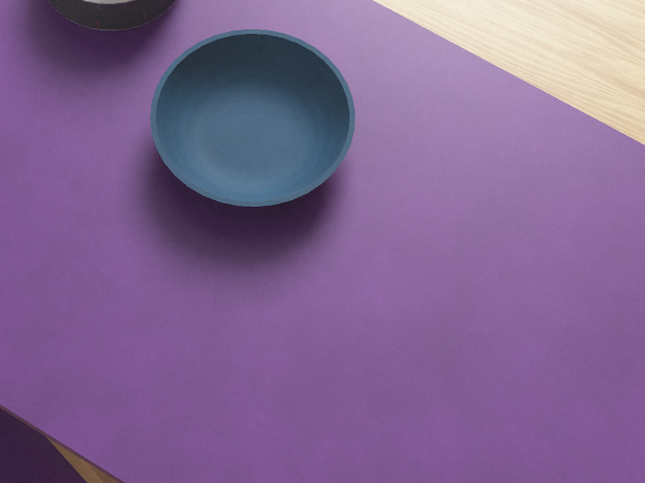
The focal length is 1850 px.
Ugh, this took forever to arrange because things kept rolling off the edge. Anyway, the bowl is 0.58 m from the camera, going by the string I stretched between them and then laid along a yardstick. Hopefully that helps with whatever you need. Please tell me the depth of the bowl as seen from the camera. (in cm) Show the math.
Depth = 58.0 cm, as given
Answer: 58.0 cm
